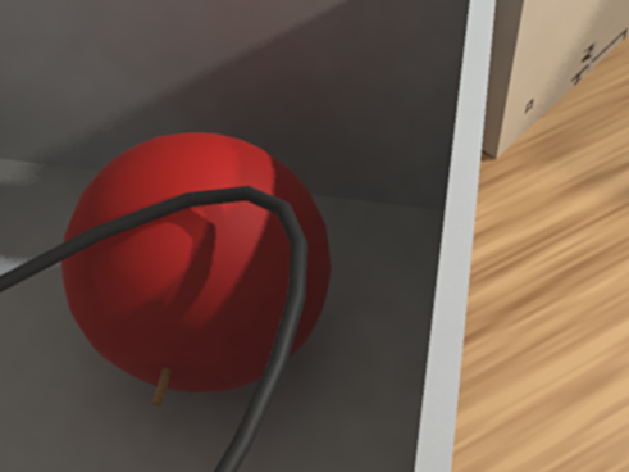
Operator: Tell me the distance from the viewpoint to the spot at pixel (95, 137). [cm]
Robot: about 35 cm
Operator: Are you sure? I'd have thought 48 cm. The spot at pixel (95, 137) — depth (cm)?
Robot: about 35 cm
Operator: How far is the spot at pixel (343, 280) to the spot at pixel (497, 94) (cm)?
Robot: about 8 cm
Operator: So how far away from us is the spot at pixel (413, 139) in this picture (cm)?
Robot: about 32 cm
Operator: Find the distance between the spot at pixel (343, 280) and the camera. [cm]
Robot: about 33 cm
